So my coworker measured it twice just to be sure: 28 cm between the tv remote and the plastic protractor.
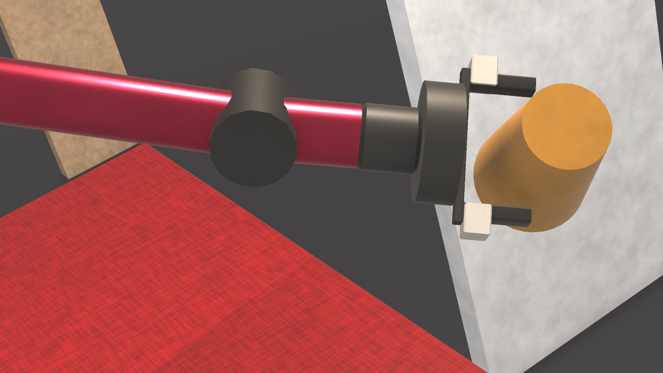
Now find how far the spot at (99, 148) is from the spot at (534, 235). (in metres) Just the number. 1.737
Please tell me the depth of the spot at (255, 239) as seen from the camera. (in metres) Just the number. 1.466
